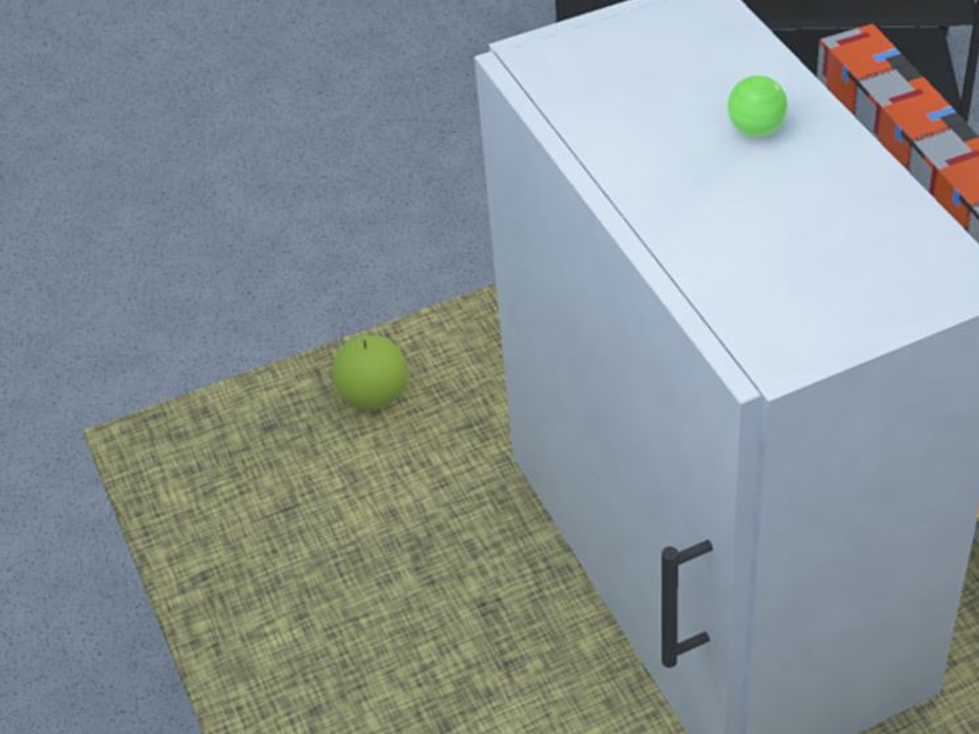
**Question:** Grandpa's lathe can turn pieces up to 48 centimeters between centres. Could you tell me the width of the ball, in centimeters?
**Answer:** around 3.9 centimeters

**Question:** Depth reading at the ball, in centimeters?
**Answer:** around 113.9 centimeters

